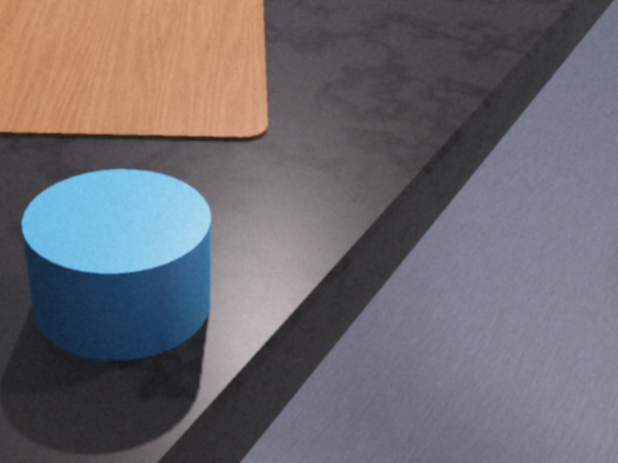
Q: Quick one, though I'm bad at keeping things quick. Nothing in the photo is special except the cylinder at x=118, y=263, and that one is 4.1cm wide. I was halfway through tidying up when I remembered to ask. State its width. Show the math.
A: Physical size ≈ 4.1 cm (as stated)
Answer: 4.1 cm
